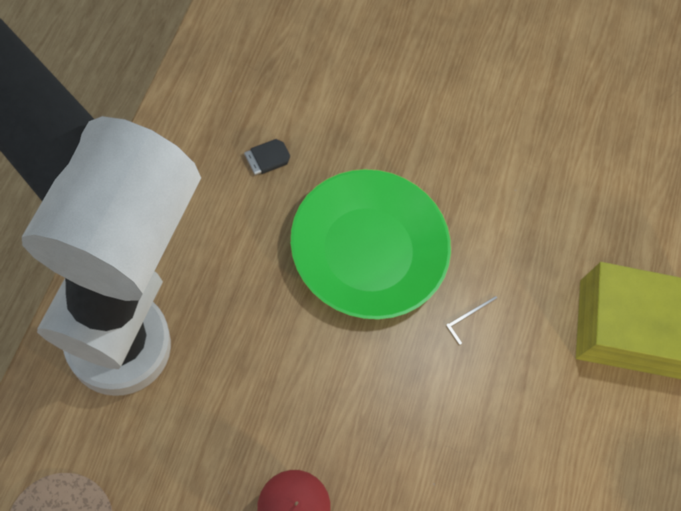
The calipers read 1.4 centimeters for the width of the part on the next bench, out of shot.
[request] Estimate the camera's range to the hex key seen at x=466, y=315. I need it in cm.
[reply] Approx. 88.5 centimeters
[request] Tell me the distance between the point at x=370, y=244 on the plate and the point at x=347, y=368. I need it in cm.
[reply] Approx. 13.6 centimeters
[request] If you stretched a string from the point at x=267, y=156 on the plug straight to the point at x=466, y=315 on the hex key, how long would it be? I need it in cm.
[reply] Approx. 27 centimeters
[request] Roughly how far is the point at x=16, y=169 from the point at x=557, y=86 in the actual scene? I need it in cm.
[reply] Approx. 68.1 centimeters
